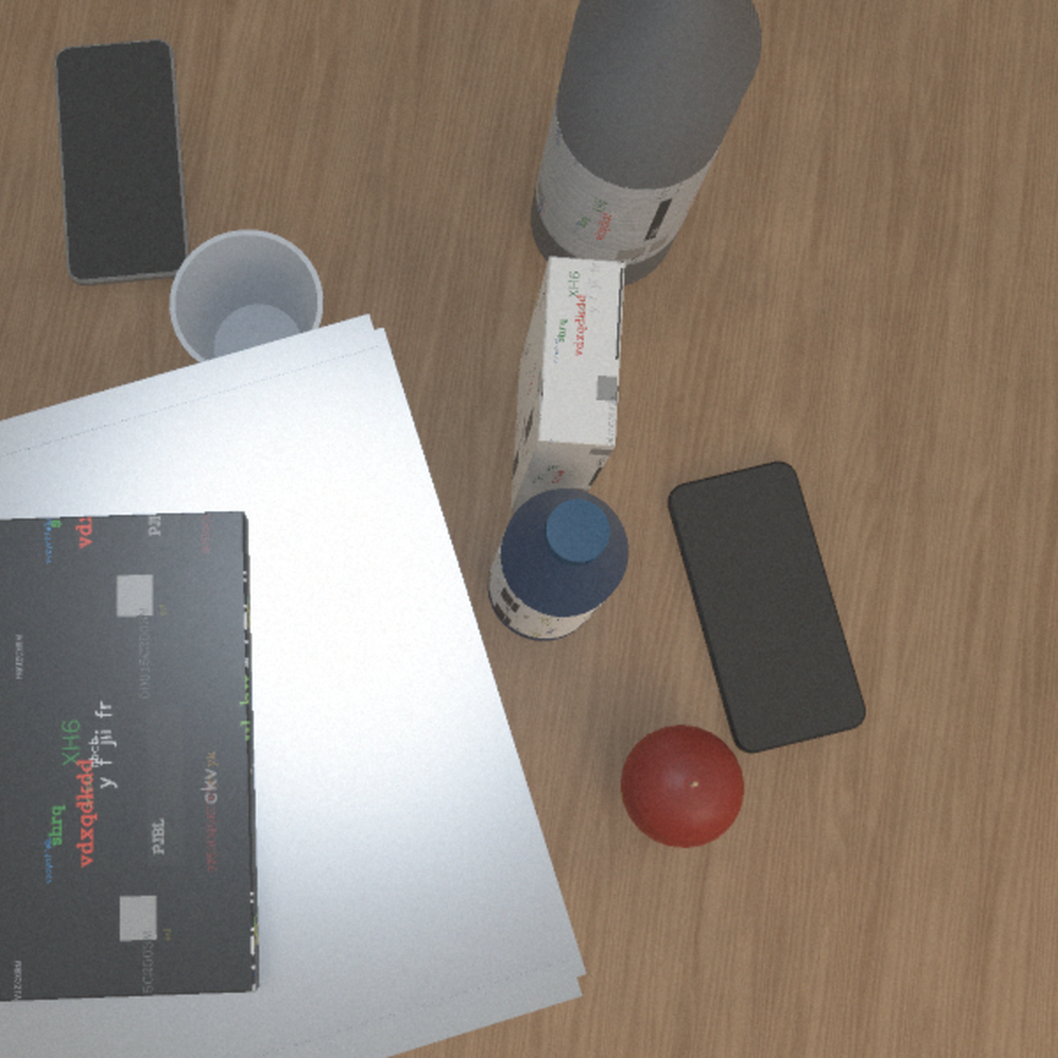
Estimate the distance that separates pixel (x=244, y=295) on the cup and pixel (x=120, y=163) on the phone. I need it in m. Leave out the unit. 0.115
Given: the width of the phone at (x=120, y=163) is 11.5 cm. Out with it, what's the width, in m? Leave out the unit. 0.115
